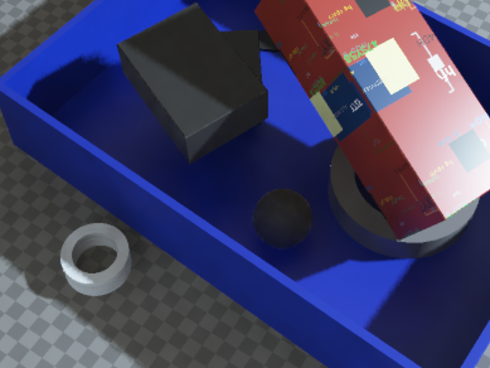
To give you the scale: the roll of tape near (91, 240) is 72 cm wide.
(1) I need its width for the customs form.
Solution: 72 cm can't be right. It looks like about 4.5 cm.
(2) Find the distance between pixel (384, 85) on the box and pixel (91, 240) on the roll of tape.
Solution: 23.9 cm.
